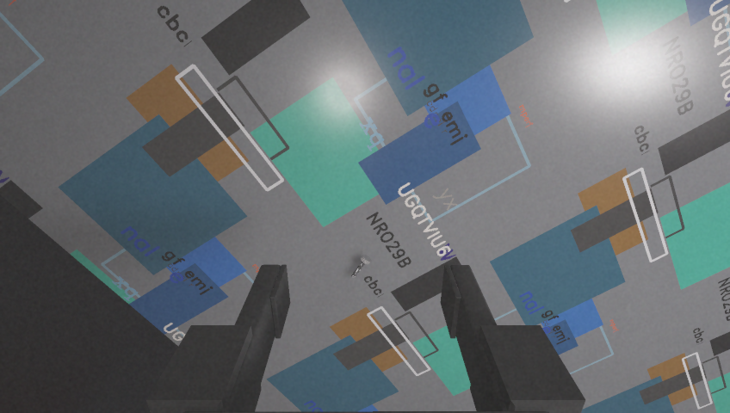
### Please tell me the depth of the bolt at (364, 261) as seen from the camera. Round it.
0.25 metres.

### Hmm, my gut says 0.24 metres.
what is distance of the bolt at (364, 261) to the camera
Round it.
0.25 metres.

